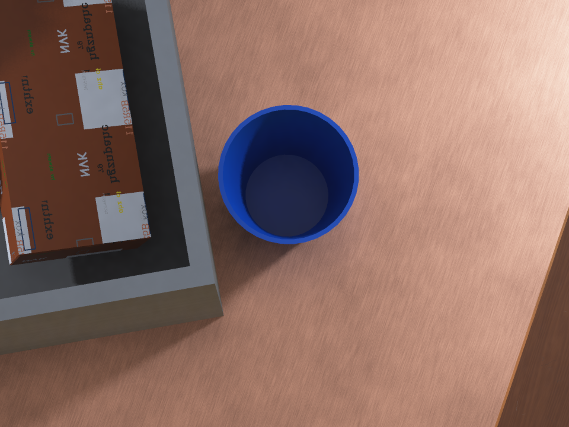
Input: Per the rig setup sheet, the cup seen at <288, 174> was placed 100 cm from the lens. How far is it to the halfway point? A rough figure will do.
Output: 50 cm
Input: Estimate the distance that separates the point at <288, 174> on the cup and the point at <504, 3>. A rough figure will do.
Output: 16 cm
